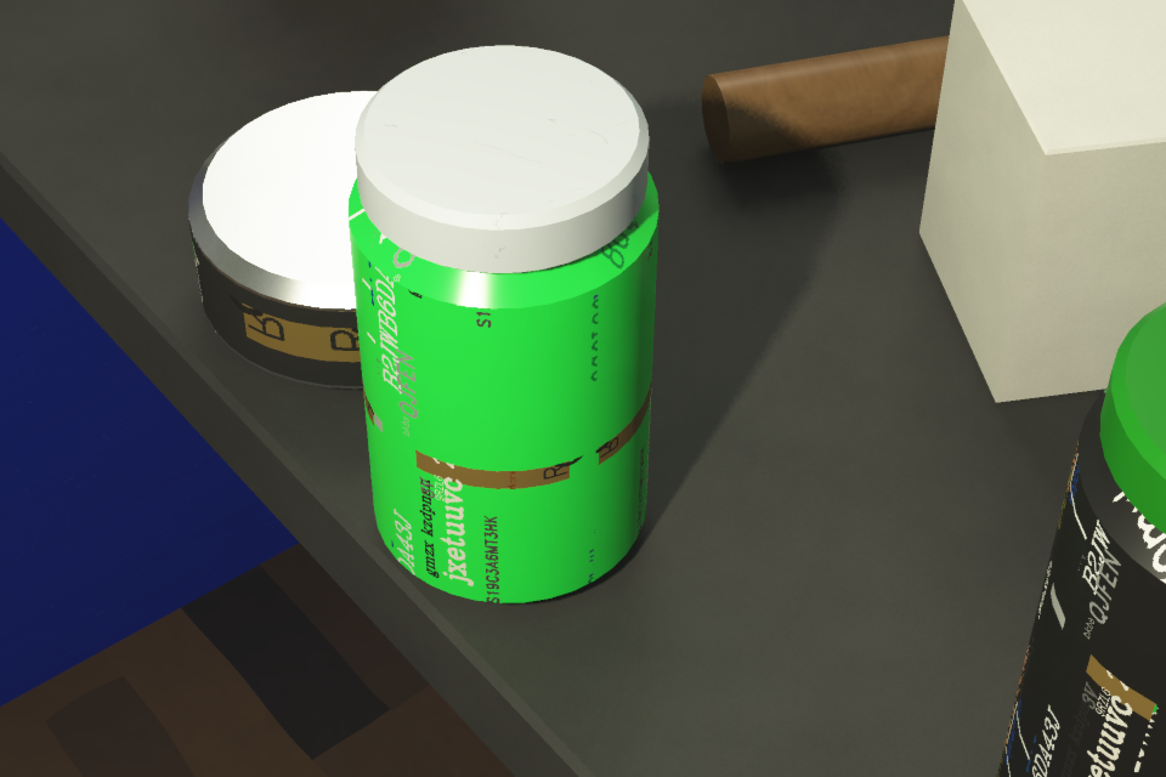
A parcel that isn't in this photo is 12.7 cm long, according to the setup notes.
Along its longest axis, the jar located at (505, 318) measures 12.4 cm.
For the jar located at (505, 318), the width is 6.2 cm.
